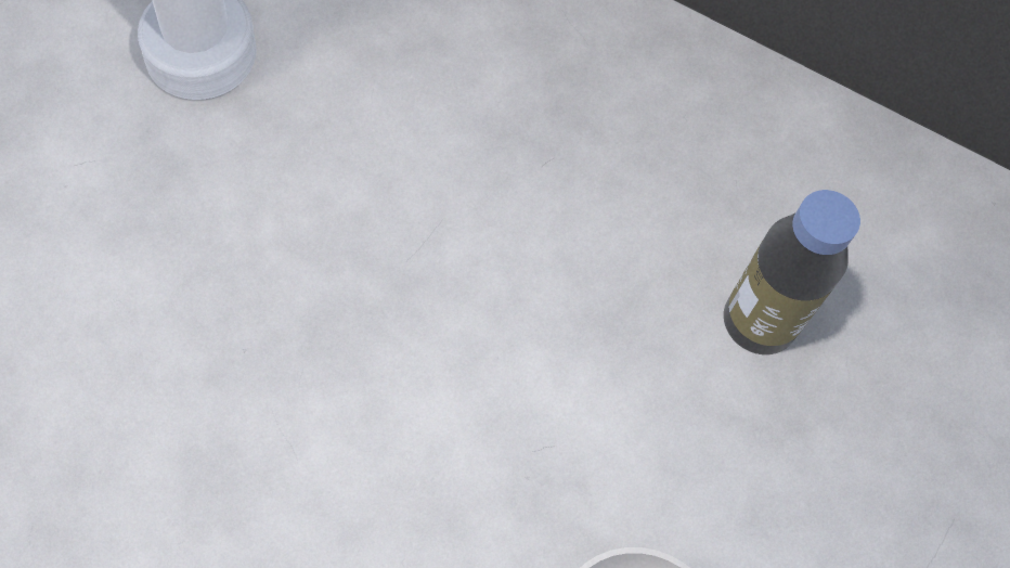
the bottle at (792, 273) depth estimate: 66.3 centimeters
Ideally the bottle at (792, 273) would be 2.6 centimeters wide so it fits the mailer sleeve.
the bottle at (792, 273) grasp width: 4.3 centimeters
